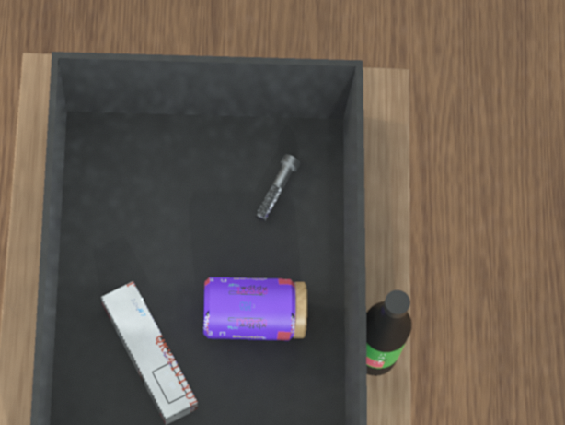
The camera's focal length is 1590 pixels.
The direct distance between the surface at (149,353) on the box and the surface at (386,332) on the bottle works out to 1 foot.
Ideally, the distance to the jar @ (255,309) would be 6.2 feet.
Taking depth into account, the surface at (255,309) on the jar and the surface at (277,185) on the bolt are 0.7 feet apart.
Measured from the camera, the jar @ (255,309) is 6.7 feet away.
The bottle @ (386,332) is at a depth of 6.4 feet.
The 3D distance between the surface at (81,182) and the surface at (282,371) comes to 1.2 feet.
